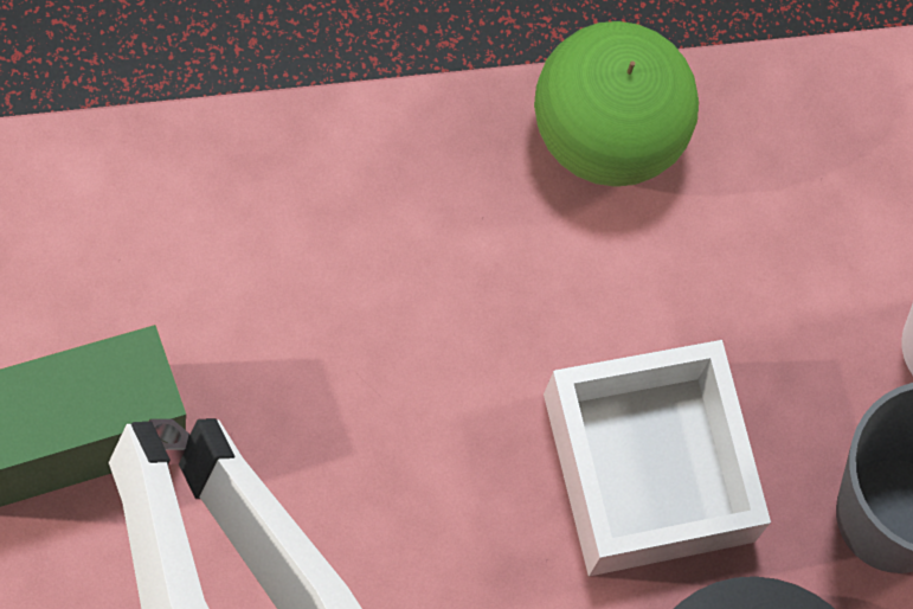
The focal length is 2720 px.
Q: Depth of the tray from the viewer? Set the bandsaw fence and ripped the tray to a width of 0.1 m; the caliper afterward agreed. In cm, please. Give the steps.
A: Physical size = 10.0 cm (your figure)
Edge pixels: (564, 478), (747, 433)
Size in the image = √((747 − 564)² + (478 − 433)²) = 188 px
Distance = focal length × physical size / size in the image = 2720 × 10.0 / 188 = 144.7 cm
